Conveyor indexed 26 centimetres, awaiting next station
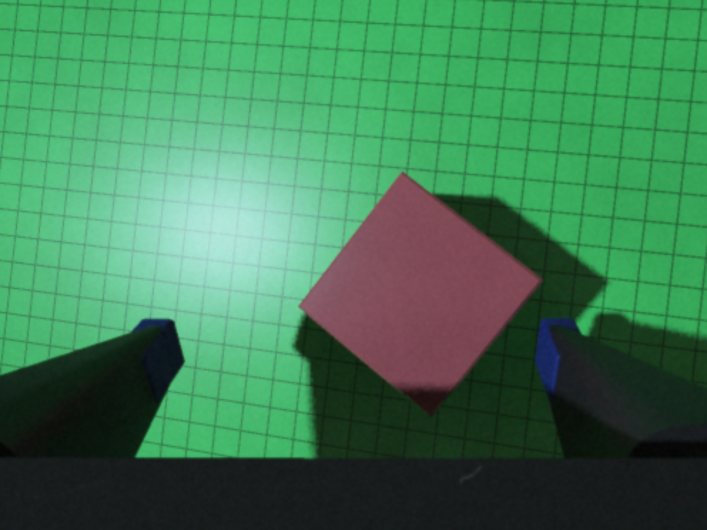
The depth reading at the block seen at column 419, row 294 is 11 centimetres.
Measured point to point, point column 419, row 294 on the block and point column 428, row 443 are 7 centimetres apart.
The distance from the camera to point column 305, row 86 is 16 centimetres.
